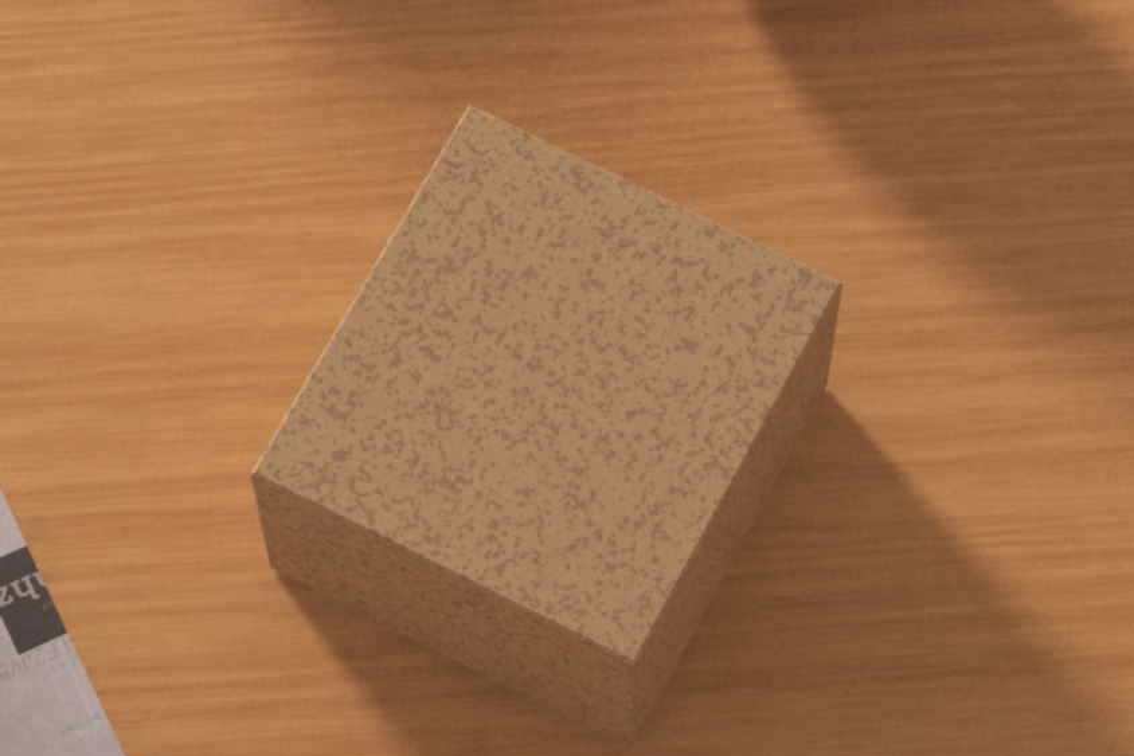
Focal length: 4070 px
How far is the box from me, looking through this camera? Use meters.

The box has a depth from the camera of 0.951 m.

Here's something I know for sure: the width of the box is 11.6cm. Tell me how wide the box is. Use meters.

The span of the box from edge to edge is 0.116 m.

